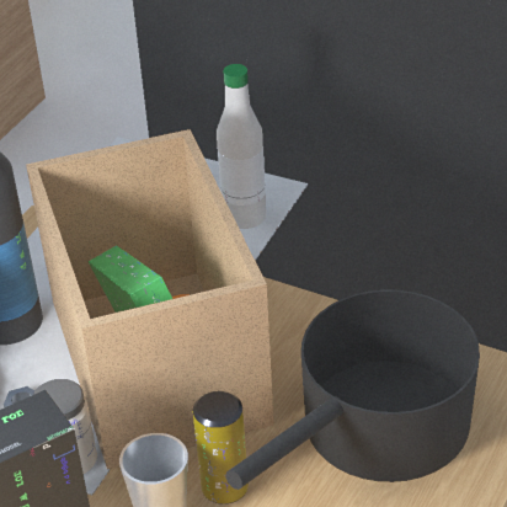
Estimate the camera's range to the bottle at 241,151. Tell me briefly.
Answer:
Maybe 1.8 m.
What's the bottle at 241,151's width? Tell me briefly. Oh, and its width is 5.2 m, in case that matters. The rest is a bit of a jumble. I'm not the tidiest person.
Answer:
About 0.06 m, going by the photo. Is 5.2 m a typo?
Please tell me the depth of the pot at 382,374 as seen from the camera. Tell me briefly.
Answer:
It's about 1.69 m away.
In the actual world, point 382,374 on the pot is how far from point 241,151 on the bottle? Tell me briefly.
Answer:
I get 0.36 m.
